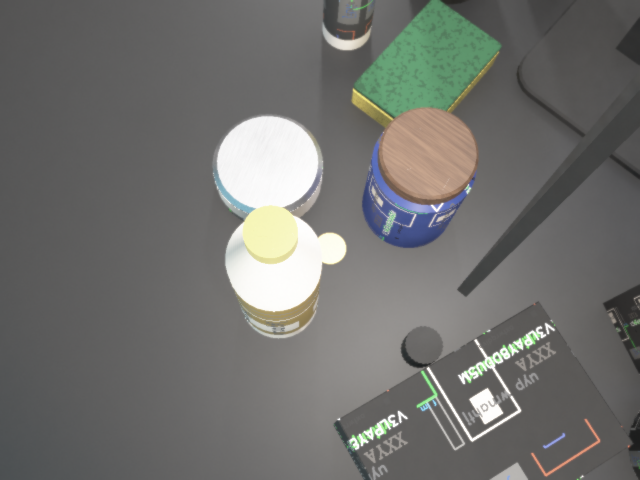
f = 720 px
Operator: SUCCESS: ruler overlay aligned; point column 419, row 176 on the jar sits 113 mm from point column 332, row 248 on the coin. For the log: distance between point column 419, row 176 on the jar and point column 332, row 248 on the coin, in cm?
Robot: 11.3cm
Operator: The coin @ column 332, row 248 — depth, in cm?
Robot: 52.5cm
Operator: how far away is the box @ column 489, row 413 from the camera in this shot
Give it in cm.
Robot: 43.3cm
